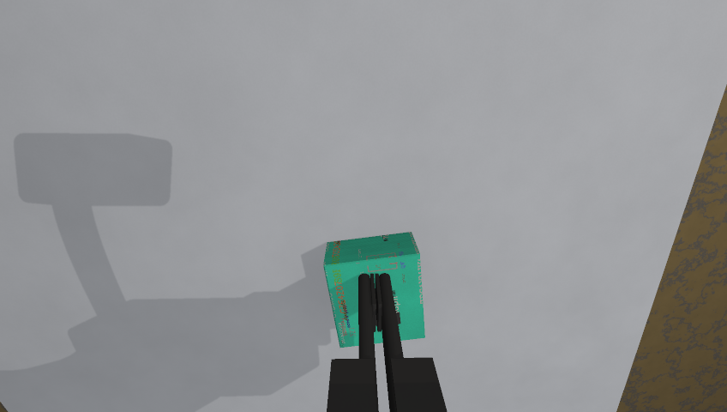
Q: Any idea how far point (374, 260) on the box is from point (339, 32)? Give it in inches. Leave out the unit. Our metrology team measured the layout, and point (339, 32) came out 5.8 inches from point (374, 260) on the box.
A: 5.8
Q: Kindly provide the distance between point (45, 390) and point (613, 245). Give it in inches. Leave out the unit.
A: 20.9
